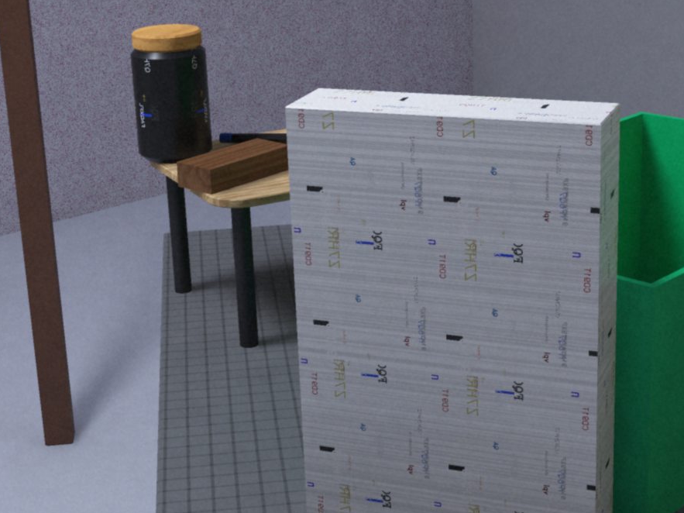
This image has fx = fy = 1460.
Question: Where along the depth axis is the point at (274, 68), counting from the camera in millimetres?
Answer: It's 4523 mm away.

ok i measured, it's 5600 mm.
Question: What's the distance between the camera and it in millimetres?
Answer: It's 5600 mm, as stated.

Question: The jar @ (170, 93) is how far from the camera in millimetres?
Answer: It's 1623 mm away.

